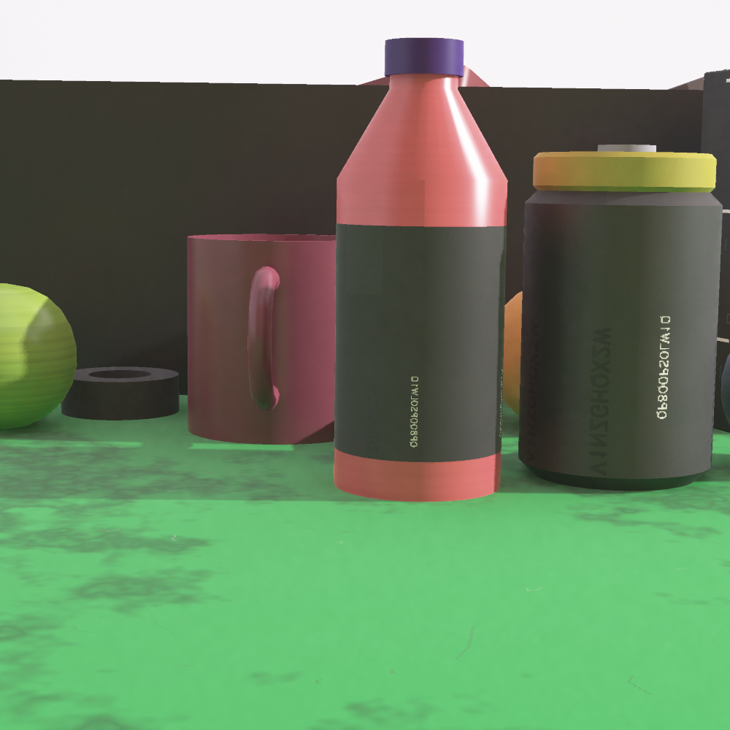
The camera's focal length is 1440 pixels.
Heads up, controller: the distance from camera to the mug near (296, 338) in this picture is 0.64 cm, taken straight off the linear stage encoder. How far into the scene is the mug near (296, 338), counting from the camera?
That 0.64 cm doesn't fit this picture. I'd estimate 0.644 metres.
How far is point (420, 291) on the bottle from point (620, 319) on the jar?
0.08 metres
